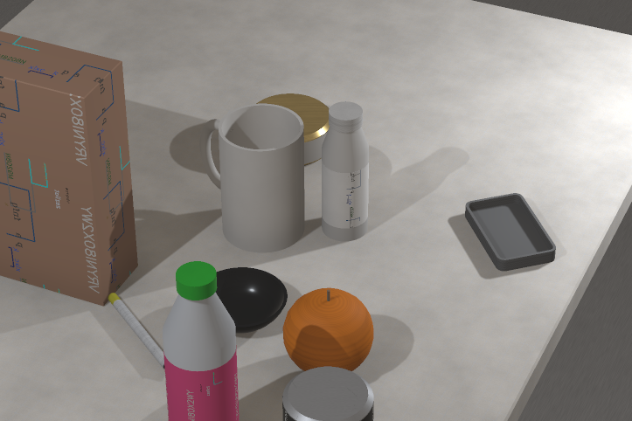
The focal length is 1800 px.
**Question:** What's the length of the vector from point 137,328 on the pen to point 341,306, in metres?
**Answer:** 0.19 metres.

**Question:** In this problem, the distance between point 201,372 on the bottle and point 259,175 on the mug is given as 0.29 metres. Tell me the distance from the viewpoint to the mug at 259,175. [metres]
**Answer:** 1.64 metres.

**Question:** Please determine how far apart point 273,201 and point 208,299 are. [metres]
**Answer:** 0.29 metres.

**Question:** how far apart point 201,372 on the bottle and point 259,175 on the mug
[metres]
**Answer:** 0.29 metres.

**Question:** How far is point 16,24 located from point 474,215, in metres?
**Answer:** 0.61 metres.

